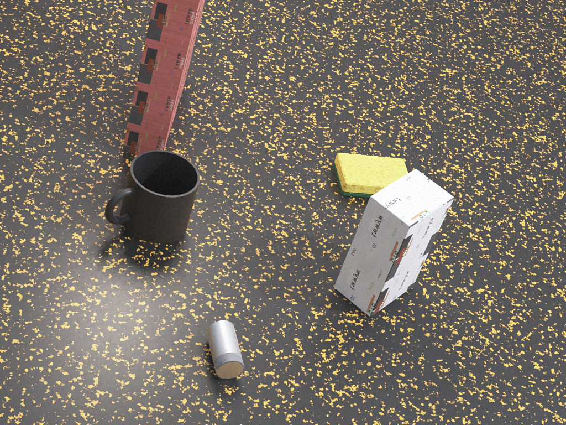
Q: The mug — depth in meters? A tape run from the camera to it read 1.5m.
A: 1.5m
